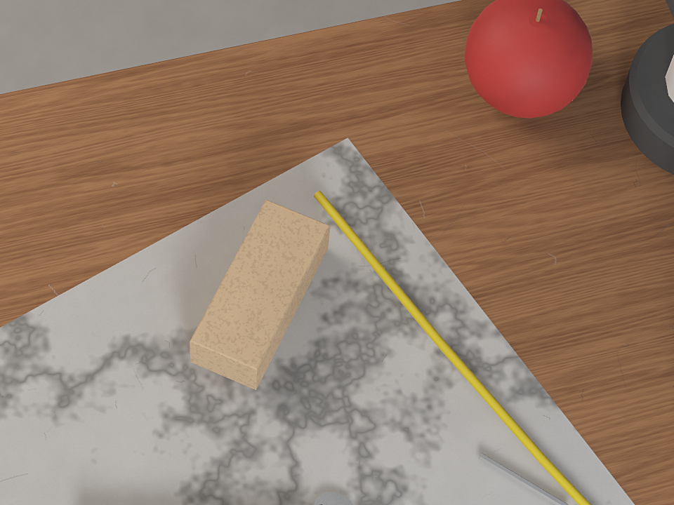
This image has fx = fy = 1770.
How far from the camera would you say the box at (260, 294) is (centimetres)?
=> around 104.4 cm
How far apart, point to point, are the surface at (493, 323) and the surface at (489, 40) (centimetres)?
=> around 17.7 cm
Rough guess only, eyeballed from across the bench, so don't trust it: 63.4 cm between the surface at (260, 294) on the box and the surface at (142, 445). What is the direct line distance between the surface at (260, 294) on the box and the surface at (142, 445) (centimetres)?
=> around 11.1 cm
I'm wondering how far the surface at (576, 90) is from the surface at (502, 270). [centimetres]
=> around 12.4 cm
